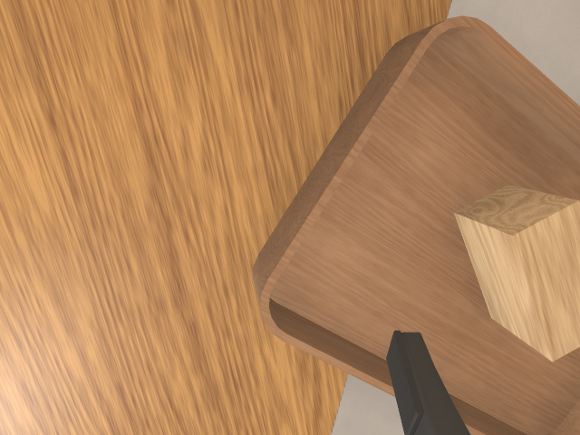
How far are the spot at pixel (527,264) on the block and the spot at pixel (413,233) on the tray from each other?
6.1 centimetres
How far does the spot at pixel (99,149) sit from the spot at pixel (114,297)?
7.9 centimetres
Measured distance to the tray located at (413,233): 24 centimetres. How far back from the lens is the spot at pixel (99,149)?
20.3 centimetres
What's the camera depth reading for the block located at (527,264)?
19.9 centimetres
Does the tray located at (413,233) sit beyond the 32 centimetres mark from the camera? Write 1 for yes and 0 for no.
0
